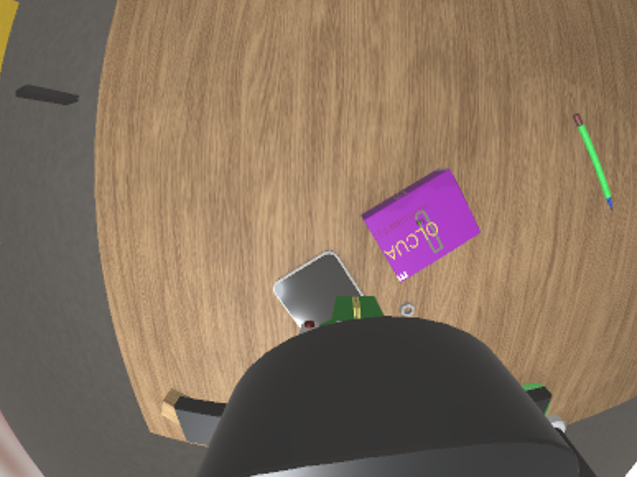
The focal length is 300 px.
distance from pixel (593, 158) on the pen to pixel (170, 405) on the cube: 59.9 centimetres
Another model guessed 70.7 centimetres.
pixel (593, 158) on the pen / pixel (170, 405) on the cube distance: 59.9 centimetres
